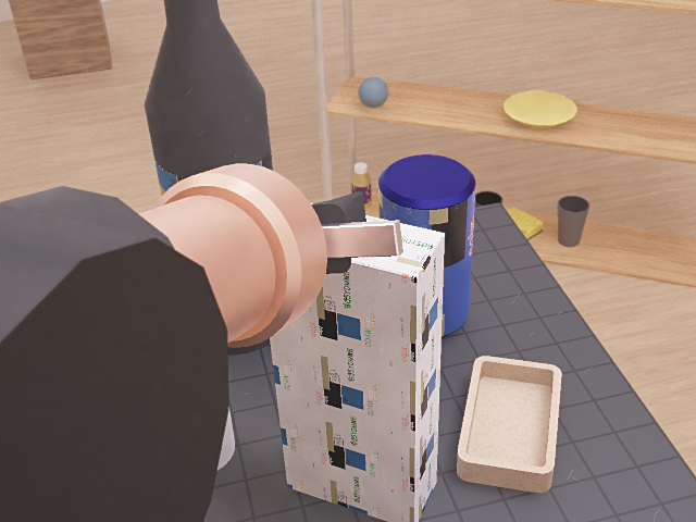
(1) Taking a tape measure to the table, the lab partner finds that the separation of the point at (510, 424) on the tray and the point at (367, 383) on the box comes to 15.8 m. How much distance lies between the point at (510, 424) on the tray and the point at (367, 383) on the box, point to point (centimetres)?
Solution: 15.8 m can't be right. It looks like about 15.8 cm.
